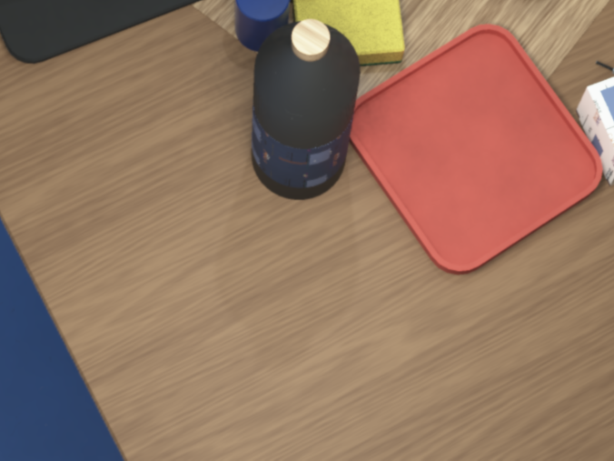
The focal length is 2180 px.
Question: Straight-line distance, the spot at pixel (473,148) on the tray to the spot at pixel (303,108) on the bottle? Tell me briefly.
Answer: That's roughly 0.29 meters.

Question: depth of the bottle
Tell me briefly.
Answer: Somewhere near 1.78 meters.

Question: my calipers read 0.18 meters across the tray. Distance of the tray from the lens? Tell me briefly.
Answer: 1.92 meters from the camera.

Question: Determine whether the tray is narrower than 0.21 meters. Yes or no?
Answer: yes

